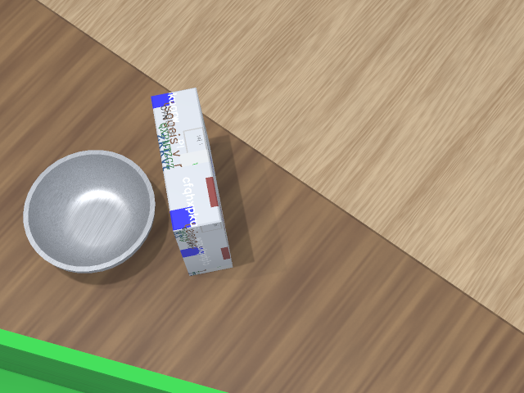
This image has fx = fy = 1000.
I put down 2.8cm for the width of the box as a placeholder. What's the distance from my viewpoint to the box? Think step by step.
True span ≈ 2.8 cm
Endpoints: (165, 186), (215, 177)
Span in the image = sqrt((215 - 165)^2 + (186 - 177)^2) = 51 px
Distance from the camera = focal length * true span / span in the image = 1000 * 2.8 / 51 = 54.9 cm
